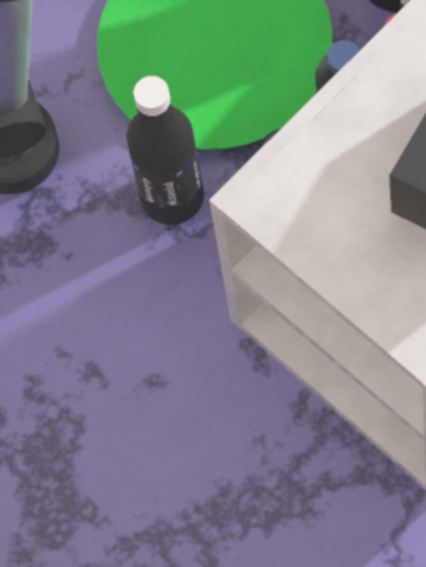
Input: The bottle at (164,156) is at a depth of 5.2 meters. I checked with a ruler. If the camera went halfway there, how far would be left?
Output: 2.6 meters
